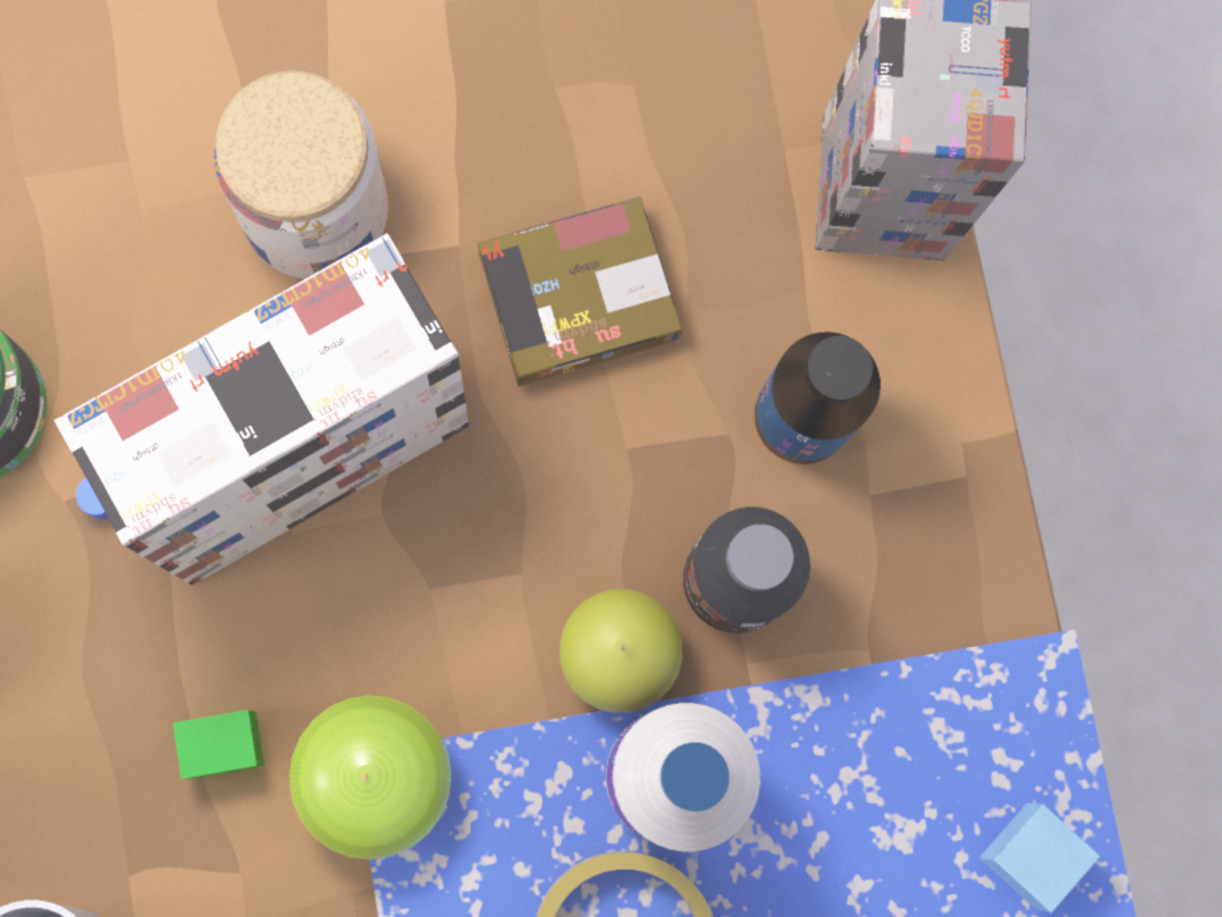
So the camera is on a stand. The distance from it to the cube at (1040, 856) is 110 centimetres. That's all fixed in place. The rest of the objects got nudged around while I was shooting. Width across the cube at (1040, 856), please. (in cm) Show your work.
Depth = 110.0 cm (as stated)
Edges: (1006, 827), (1072, 887)
Apparent size = sqrt((1072 - 1006)^2 + (887 - 827)^2) = 89 px
Focal length ≈ 2280 px
True size = depth * apparent size / focal length = 110.0 * 89 / 2280 = 4.3 cm
